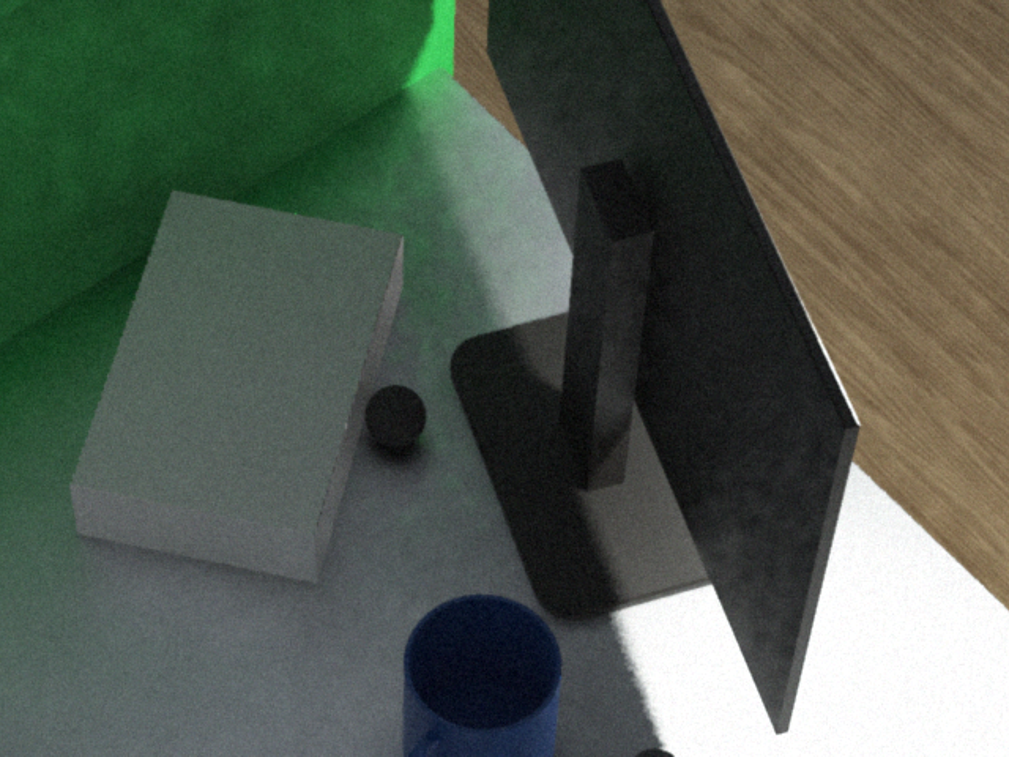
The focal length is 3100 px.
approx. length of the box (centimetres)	24
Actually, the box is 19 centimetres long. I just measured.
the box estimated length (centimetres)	19
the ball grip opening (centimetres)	3
